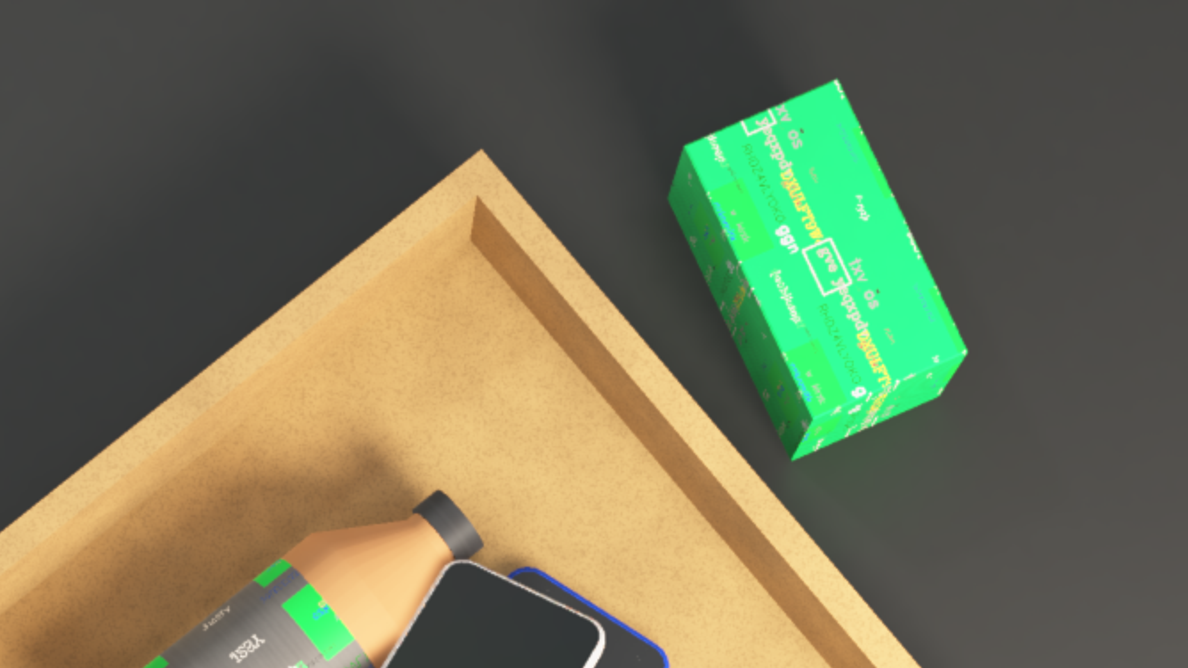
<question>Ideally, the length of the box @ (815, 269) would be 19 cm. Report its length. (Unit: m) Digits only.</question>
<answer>0.13</answer>
